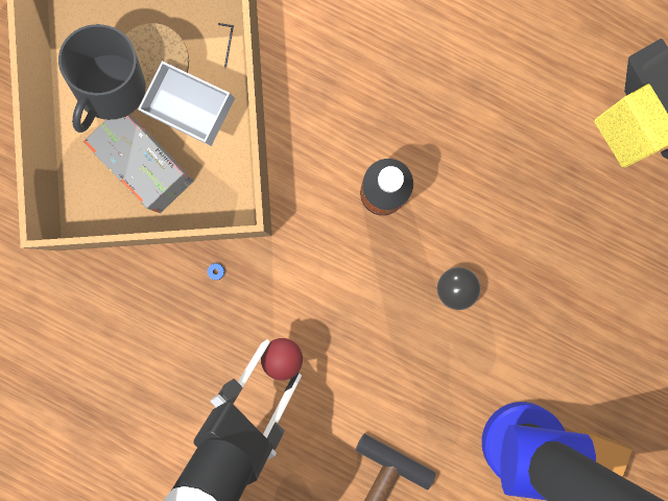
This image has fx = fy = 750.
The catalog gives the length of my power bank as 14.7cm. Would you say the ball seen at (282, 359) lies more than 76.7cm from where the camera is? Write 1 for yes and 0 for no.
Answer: 1
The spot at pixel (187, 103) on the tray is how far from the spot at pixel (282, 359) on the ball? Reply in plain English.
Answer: Estimated: 35.3cm.
